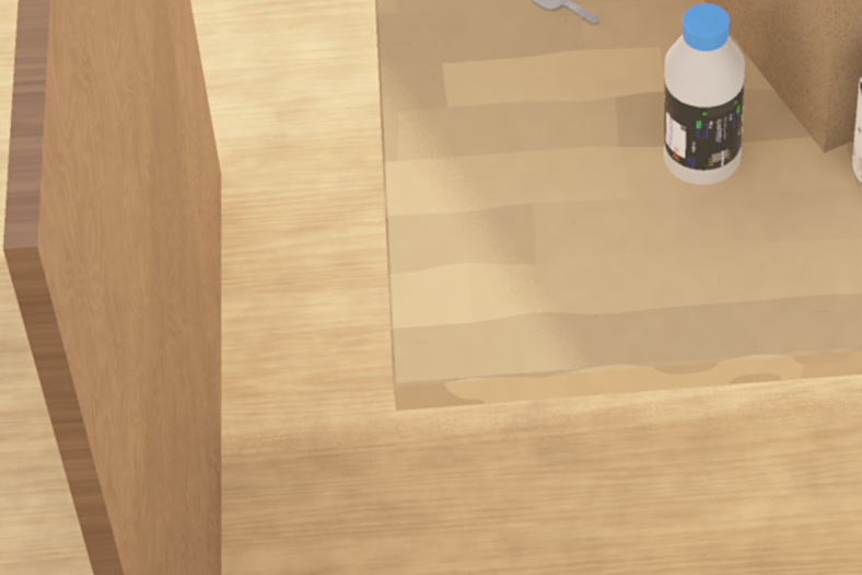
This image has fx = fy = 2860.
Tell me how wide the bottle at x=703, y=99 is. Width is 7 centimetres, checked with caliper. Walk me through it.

True span = 7.0 cm (your figure)
There's nothing to calculate: the width is 7.0 cm.
